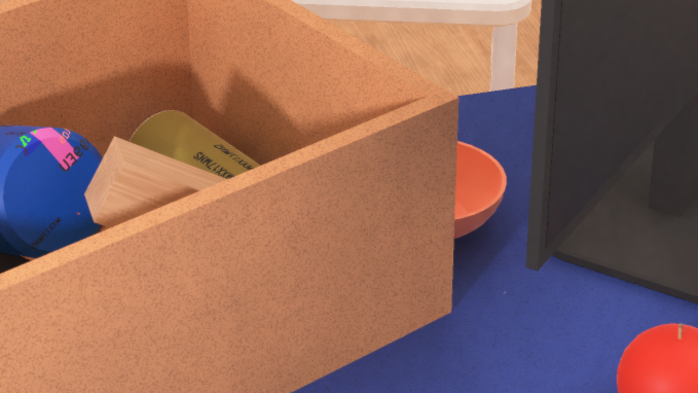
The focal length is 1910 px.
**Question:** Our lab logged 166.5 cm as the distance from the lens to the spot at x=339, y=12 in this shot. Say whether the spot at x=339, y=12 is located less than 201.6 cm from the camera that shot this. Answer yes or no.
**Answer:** yes

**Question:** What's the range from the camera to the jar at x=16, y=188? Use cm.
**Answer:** The depth is 89.8 cm.

